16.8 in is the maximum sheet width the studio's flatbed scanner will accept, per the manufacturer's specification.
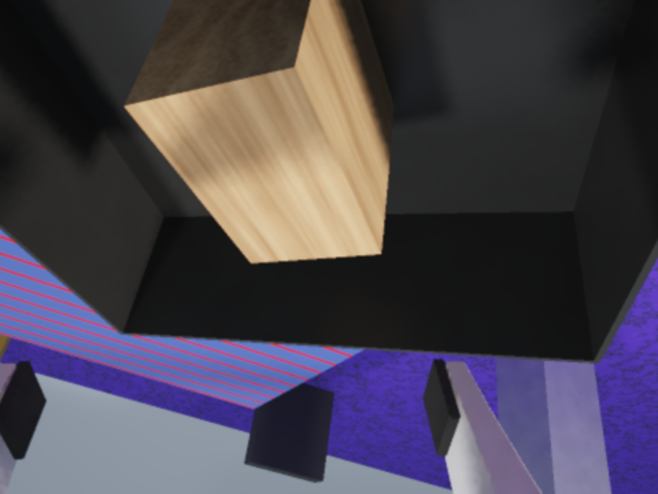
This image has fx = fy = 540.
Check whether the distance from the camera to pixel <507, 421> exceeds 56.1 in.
Yes
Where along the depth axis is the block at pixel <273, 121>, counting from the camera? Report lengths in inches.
Approximately 5.3 in
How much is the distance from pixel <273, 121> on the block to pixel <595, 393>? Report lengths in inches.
Approximately 71.9 in
